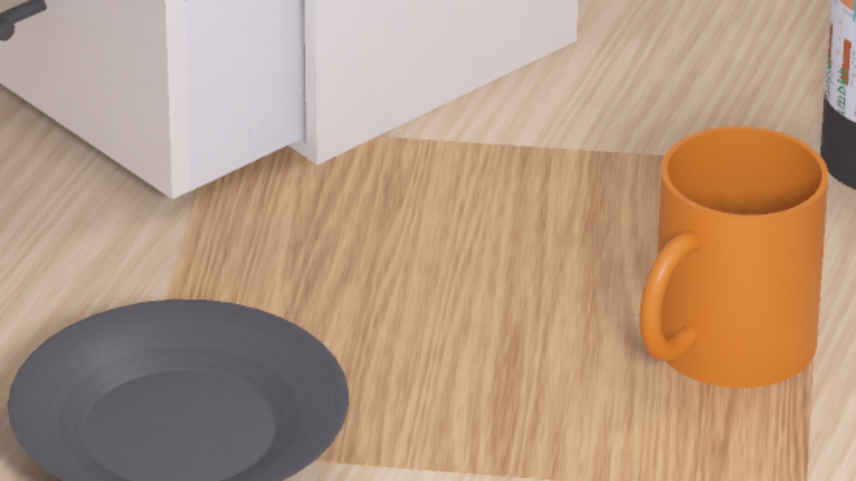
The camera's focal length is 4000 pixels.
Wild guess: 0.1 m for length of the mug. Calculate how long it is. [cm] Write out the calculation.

Depth ≈ 190.3 cm
Edge pixels: (723, 385), (745, 127)
Size in pixels = √((745 − 723)² + (385 − 127)²) = 259 px
Physical size = depth × size in pixels / focal length = 190.3 × 259 / 4000 = 12.3 cm
